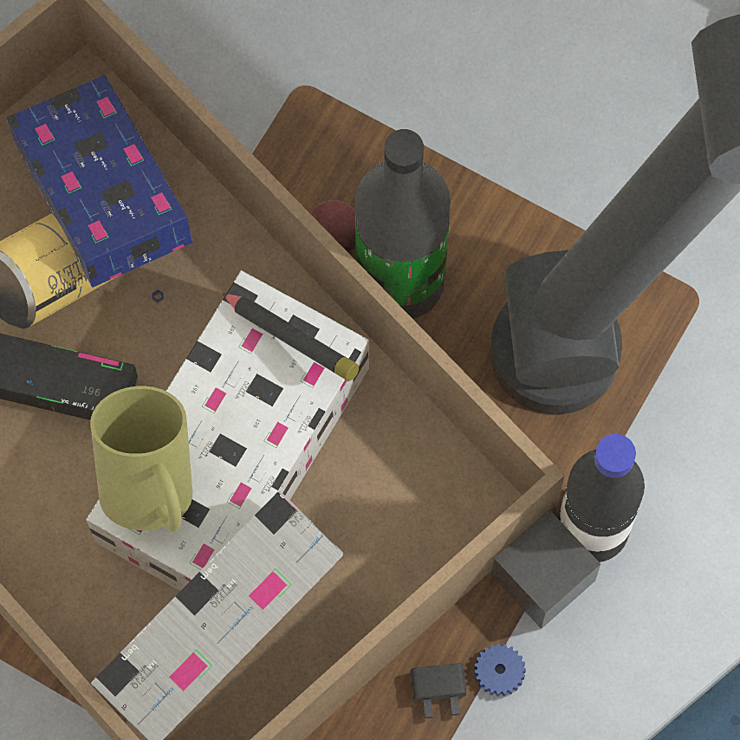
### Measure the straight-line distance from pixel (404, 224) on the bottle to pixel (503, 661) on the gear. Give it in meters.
0.37

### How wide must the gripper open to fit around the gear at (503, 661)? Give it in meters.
0.04

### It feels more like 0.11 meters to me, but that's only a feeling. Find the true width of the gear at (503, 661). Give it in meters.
0.04

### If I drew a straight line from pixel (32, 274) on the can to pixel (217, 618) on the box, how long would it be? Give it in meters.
0.34

